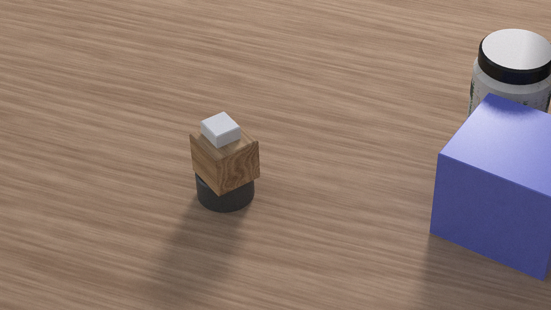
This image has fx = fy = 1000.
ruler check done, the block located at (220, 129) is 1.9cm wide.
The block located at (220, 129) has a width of 1.9cm.
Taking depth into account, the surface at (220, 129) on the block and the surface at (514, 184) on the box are 16.6cm apart.
